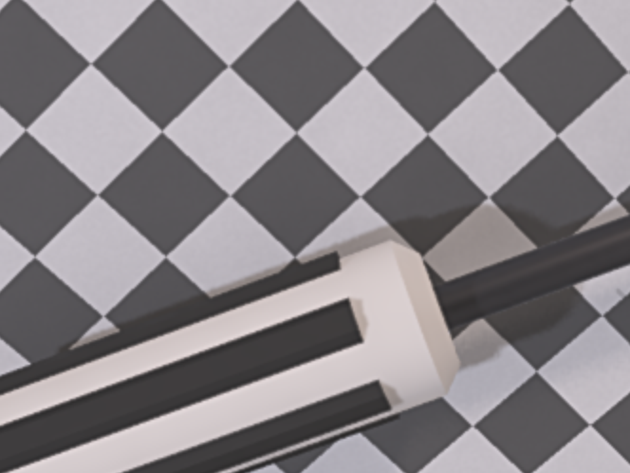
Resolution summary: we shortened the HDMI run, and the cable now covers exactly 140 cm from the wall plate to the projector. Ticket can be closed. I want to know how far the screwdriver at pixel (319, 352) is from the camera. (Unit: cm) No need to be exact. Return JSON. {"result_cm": 13}
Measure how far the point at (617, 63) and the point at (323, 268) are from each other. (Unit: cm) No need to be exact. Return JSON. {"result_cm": 5}
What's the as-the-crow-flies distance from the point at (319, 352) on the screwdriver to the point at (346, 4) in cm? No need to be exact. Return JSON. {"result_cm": 4}
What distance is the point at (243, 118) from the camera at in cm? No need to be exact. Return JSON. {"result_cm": 14}
